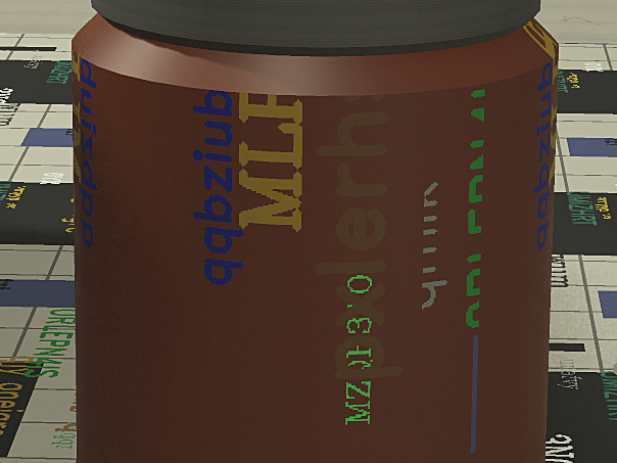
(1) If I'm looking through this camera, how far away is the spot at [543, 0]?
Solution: Roughly 97 centimetres
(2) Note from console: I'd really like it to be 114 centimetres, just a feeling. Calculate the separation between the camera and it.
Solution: Roughly 97 centimetres
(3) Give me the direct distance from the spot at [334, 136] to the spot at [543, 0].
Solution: Roughly 51.5 centimetres
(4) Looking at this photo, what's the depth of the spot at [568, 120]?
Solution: Roughly 86.6 centimetres
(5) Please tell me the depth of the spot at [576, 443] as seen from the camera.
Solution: Roughly 59.3 centimetres
